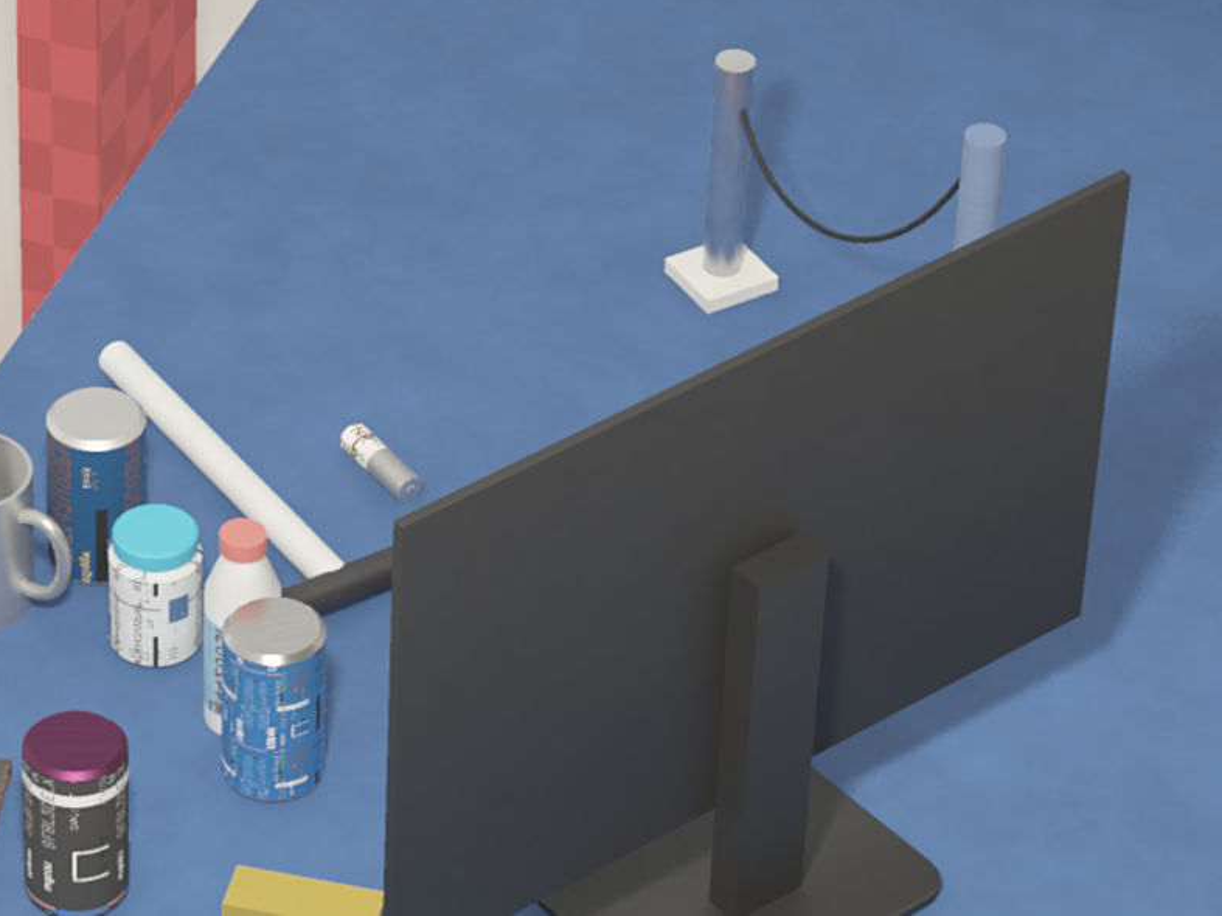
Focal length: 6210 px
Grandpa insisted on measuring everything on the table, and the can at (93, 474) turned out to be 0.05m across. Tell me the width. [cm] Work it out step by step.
Real size: about 5.0 cm, as given
So the width is 5.0 cm.
